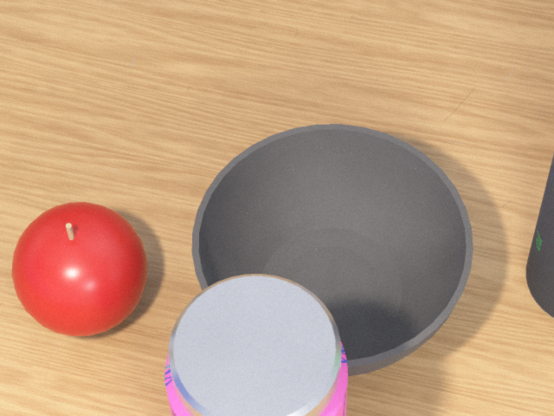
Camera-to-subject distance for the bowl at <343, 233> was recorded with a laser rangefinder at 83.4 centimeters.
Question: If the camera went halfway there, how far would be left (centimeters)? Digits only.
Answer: 41.7

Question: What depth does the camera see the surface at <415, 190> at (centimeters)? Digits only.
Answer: 81.1

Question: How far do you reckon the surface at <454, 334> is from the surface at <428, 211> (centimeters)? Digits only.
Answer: 6.6

